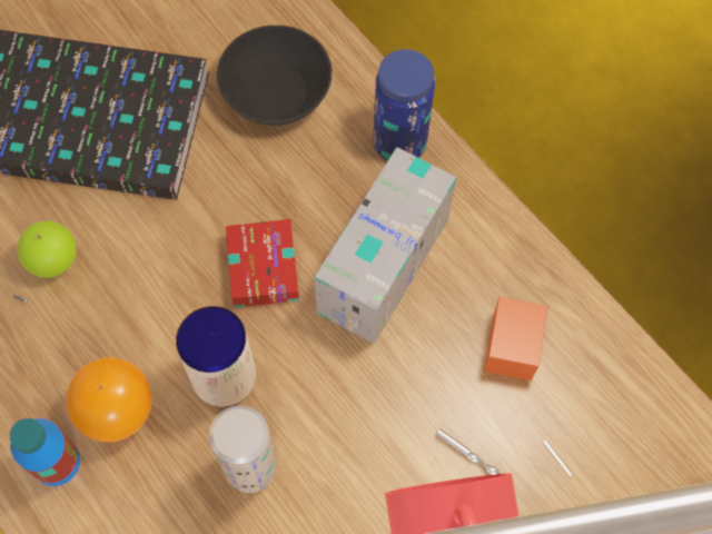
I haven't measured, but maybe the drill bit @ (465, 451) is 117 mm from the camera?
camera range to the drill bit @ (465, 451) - 1092 mm
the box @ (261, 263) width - 69 mm
